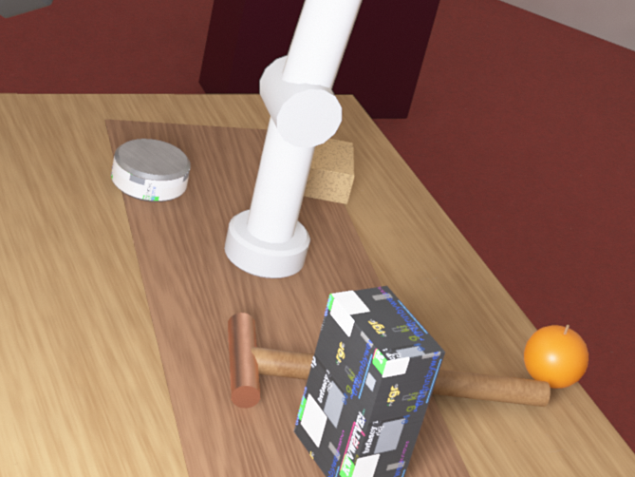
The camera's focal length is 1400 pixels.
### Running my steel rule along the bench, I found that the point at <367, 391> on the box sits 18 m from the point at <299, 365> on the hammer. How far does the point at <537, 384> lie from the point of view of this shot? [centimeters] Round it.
136 cm

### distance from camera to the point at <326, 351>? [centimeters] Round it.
120 cm

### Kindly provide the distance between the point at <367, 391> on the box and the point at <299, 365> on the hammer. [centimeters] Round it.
About 18 cm, going by the photo. Is 18 m a typo?

